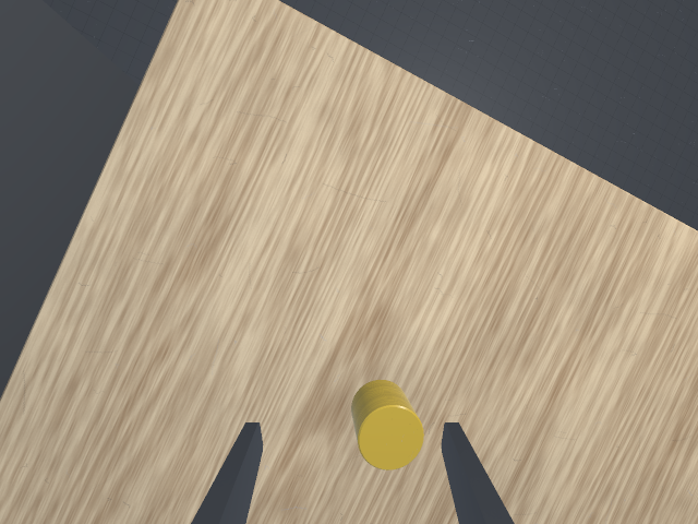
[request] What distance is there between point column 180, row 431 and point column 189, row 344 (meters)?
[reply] Roughly 0.055 meters.
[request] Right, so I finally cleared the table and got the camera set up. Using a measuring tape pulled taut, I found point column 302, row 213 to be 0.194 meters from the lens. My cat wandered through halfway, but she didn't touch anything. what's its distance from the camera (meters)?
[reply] 0.194 meters.
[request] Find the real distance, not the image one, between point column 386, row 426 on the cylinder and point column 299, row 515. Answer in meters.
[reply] Roughly 0.097 meters.
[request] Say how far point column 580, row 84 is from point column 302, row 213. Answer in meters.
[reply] Roughly 1.35 meters.
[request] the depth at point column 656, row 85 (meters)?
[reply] Roughly 1.124 meters.
